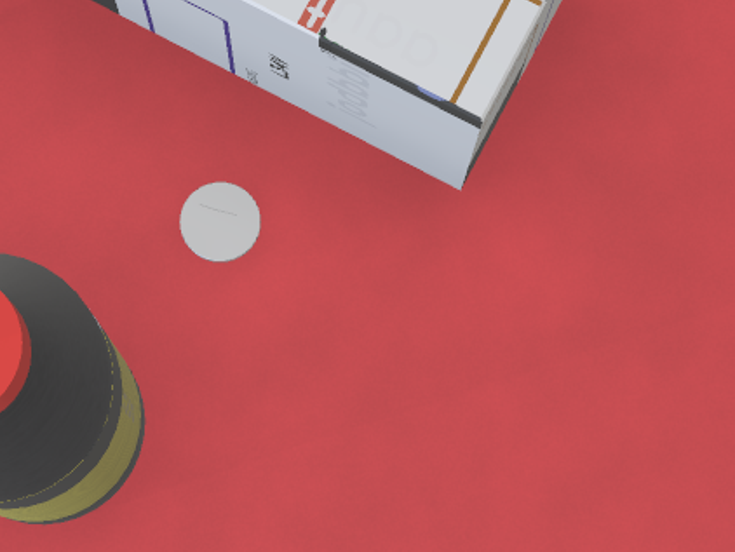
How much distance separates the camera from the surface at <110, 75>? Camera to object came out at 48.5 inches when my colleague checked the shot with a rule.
48.5 inches
